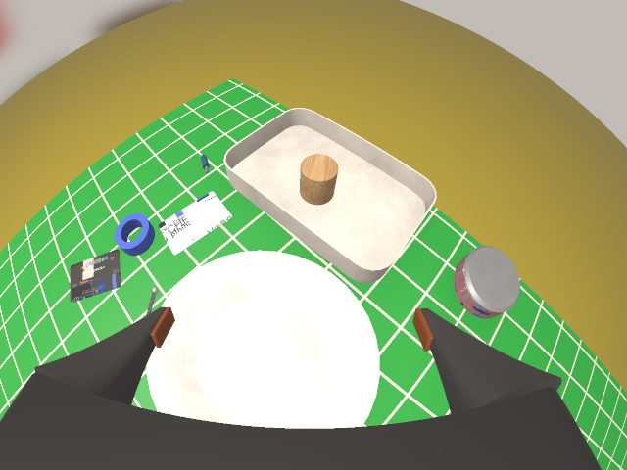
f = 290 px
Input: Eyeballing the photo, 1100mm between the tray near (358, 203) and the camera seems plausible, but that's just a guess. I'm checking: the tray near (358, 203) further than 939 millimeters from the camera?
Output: no
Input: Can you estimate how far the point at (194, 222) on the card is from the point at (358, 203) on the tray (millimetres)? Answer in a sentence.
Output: Between the point at (358, 203) on the tray and the point at (194, 222) on the card, the distance is 207 millimeters.
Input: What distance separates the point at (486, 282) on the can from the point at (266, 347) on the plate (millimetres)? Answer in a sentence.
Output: Taking depth into account, the point at (486, 282) on the can and the point at (266, 347) on the plate are 247 millimeters apart.
